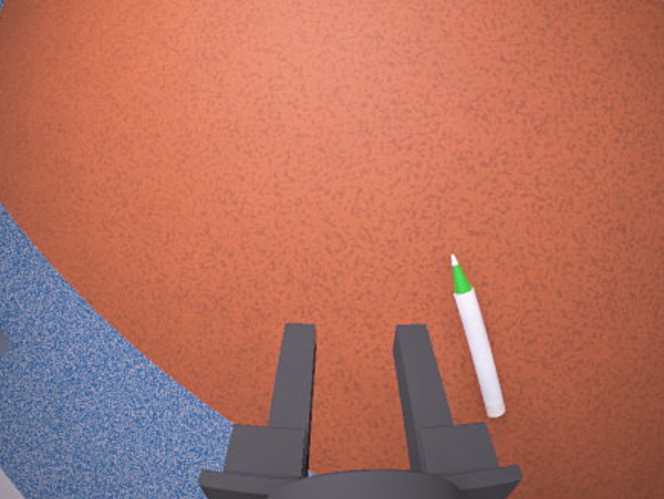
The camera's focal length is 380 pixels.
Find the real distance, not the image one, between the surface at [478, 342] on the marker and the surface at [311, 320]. Straight line: 129 millimetres.
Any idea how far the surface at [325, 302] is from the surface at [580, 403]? ~231 millimetres
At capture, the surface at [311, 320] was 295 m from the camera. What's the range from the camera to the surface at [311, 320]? 295 m can't be right. It looks like about 295 millimetres.
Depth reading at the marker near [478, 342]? Estimated at 248 millimetres.
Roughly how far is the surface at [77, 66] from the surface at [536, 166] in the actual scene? I'd say 479 millimetres.
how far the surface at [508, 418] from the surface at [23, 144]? About 638 millimetres apart.
